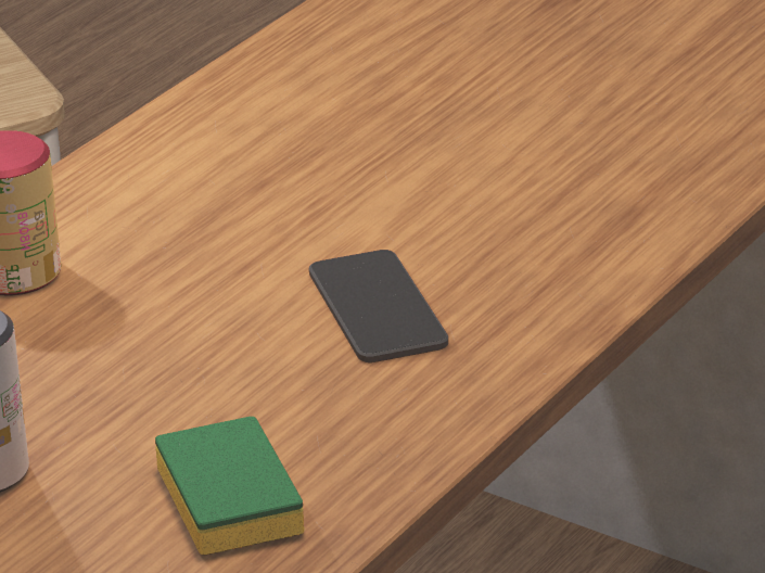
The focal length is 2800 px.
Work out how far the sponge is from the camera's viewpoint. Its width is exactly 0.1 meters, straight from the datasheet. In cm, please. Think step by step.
Real span ≈ 10.0 cm (from the question)
Opposite edges: (172, 497), (286, 472)
Apparent span = √((286 - 172)² + (497 - 472)²) = 117 px
Distance = focal length · real span / apparent span = 2800 · 10.0 / 117 = 239.3 cm
